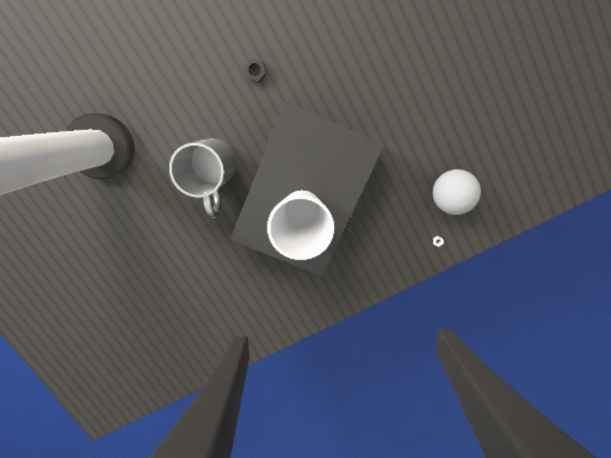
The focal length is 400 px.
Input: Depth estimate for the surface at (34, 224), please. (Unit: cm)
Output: Maybe 60.3 centimetres.
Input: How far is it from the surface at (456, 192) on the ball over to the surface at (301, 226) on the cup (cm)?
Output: Roughly 20.7 centimetres in a straight line.
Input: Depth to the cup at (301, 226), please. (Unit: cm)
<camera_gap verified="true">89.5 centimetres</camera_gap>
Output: The answer is 89.5 centimetres.
